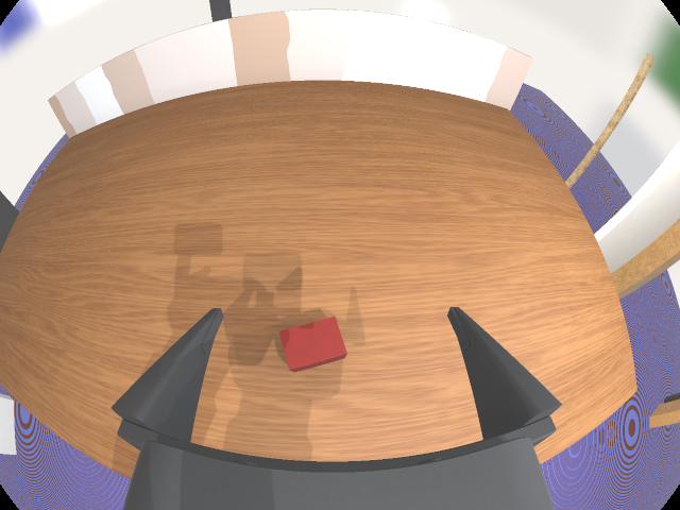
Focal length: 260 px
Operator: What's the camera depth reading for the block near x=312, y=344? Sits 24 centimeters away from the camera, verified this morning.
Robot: 24 centimeters
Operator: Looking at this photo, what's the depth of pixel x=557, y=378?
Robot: 25.1 centimeters
